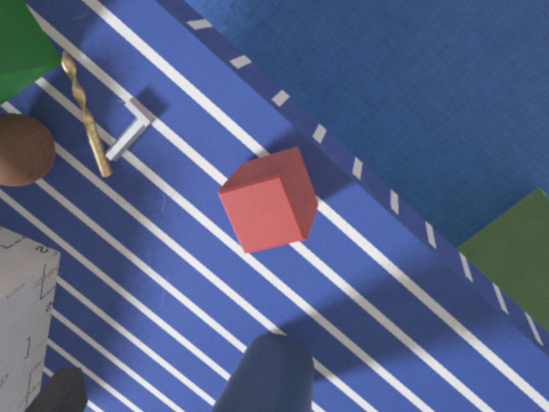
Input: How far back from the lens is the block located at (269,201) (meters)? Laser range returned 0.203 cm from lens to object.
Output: That 0.203 cm doesn't fit this picture. I'd estimate 0.203m.
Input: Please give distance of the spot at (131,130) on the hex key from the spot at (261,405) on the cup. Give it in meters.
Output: 0.158m.
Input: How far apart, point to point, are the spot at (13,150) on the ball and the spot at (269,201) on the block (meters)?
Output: 0.137m.
